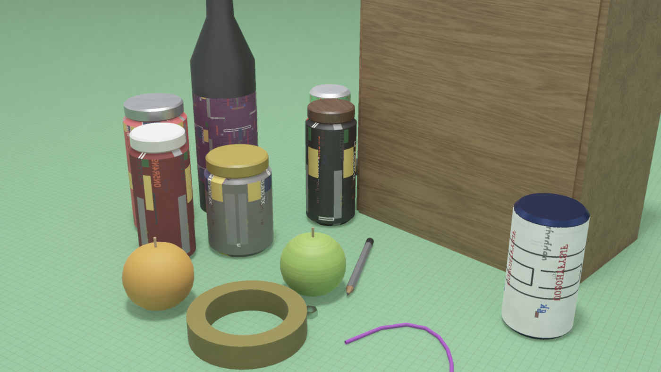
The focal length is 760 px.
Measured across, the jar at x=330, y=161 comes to 6cm.
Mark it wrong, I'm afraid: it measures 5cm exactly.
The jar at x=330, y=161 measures 5cm across.
